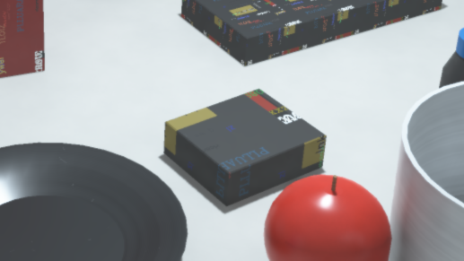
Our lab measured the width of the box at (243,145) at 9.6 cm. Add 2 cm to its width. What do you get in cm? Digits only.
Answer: 11.6
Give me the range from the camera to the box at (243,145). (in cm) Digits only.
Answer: 77.5
